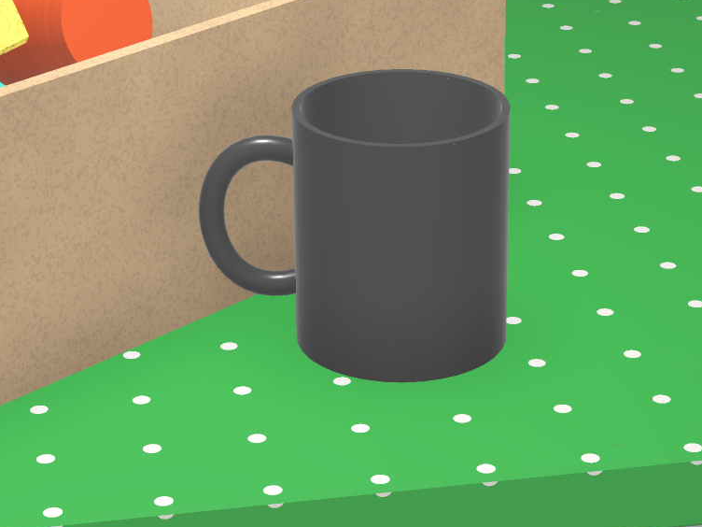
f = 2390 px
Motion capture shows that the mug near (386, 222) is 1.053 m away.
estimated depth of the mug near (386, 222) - 1.053 m.
